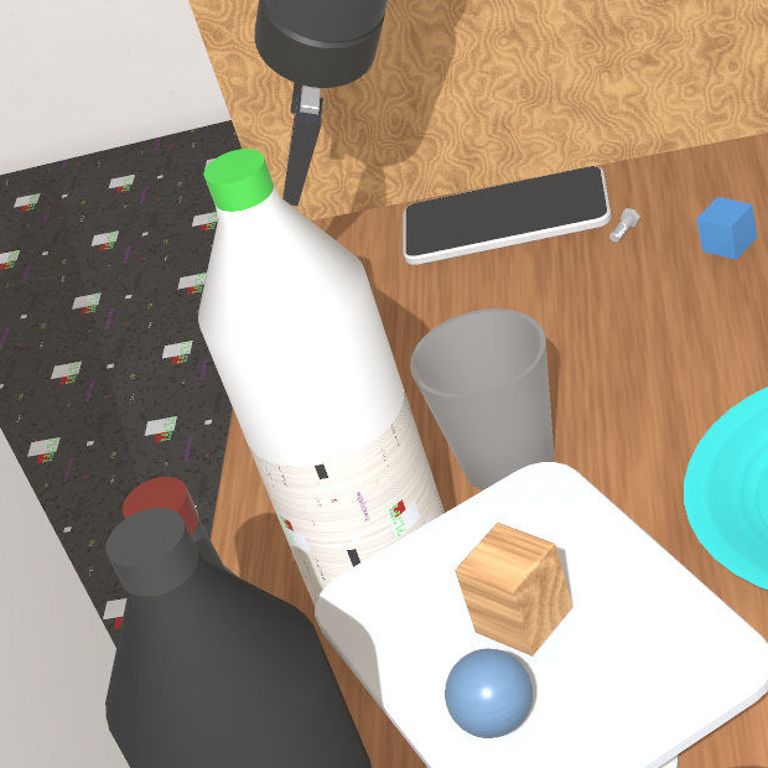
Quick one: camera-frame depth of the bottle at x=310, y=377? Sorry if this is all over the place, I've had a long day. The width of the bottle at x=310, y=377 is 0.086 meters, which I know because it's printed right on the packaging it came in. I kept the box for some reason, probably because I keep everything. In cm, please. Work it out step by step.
Physical size = 8.6 cm (from the question)
Opposite edges: (228, 396), (385, 331)
Size in the image = sqrt((385 - 228)**2 + (396 - 331)**2) = 170 px
Focal length ~ 1730 px
Distance from the camera = focal length * physical size / size in the image = 1730 * 8.6 / 170 = 87.5 cm
